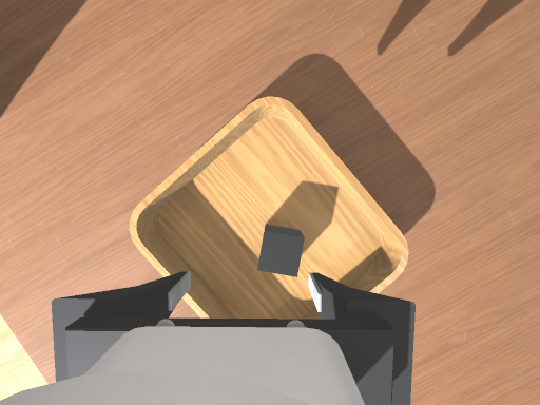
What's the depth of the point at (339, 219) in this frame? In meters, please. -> I'd say 0.26 m.
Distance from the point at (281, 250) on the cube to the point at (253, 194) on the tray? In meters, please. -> It comes to 0.07 m.
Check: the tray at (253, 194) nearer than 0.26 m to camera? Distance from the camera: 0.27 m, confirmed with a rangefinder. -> no
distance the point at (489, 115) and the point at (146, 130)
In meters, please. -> I get 0.38 m.
